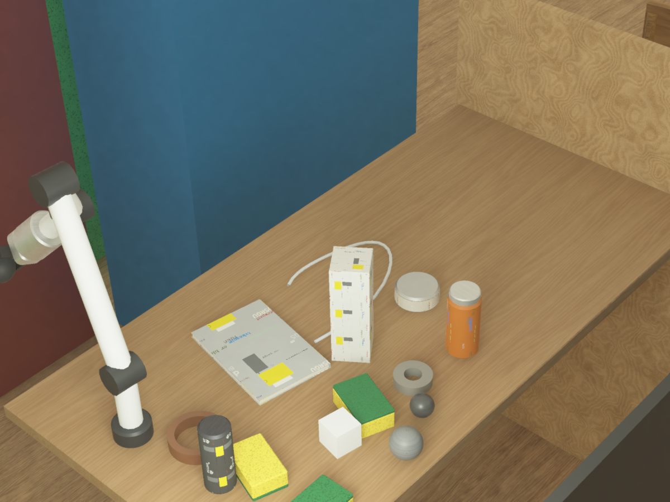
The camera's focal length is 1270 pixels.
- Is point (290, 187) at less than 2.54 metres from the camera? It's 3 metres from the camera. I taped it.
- No
